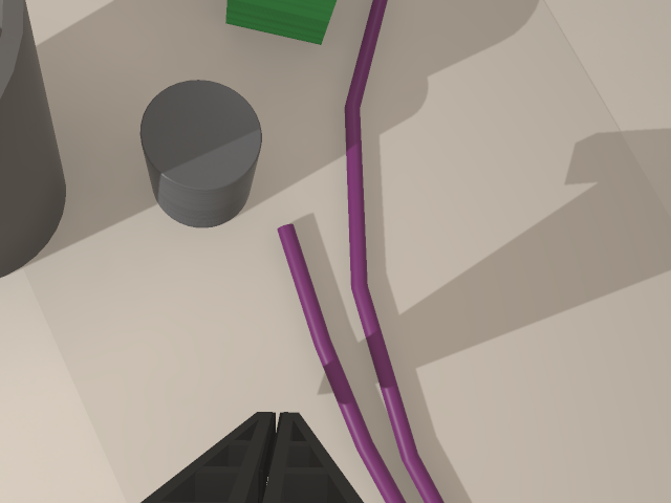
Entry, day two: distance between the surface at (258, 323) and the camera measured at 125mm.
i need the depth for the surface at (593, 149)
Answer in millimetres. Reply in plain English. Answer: The camera is 157 millimetres from the surface at (593, 149).
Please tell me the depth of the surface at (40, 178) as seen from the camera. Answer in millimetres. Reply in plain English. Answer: The camera is 92 millimetres from the surface at (40, 178).
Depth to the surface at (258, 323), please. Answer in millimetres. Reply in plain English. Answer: 125 millimetres.
